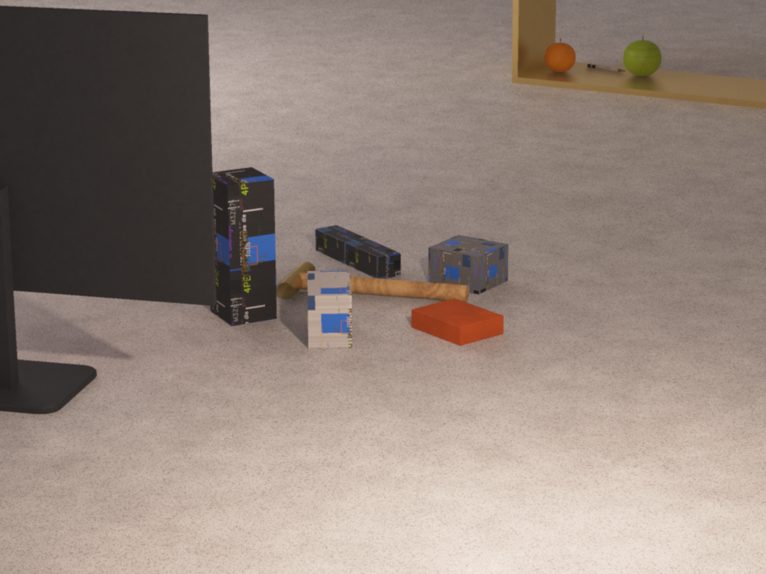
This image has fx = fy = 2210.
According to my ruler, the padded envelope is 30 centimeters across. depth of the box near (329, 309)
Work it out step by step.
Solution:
True size ≈ 6.0 cm
Edges: (307, 309), (351, 309)
Size in pixels = 351 - 307 = 44 px
Depth = focal length * true size / size in pixels = 2210 * 6.0 / 44 = 301.4 cm
